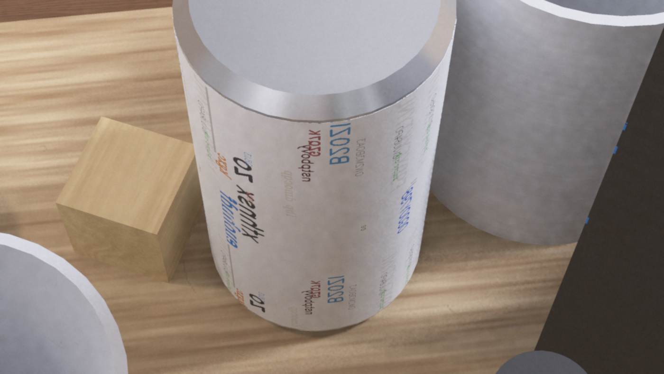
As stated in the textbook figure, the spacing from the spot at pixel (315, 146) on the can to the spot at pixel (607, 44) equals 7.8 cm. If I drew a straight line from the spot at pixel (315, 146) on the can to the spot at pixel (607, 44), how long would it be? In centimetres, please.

7.8 cm.

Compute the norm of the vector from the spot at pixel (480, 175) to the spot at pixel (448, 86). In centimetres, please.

3.4 cm.

